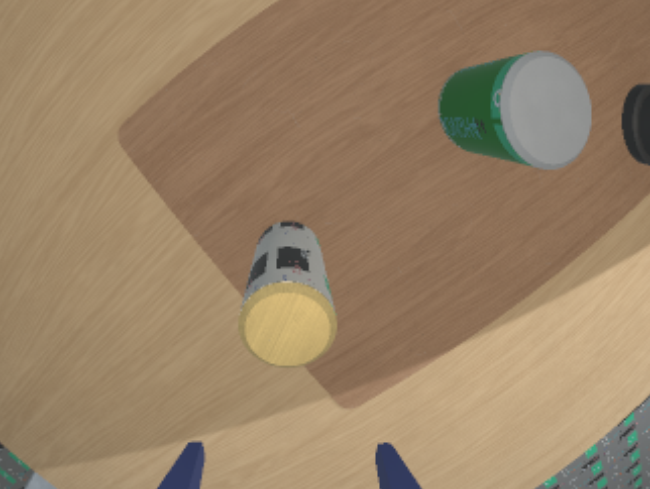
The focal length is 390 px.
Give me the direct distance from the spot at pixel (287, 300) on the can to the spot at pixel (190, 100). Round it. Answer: 19 centimeters
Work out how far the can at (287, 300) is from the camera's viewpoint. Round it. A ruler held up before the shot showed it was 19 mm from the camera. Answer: About 19 centimeters, going by the photo. Is 19 mm a typo?
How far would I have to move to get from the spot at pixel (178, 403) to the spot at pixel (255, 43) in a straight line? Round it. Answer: 35 centimeters
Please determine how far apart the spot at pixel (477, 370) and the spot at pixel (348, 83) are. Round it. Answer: 32 centimeters
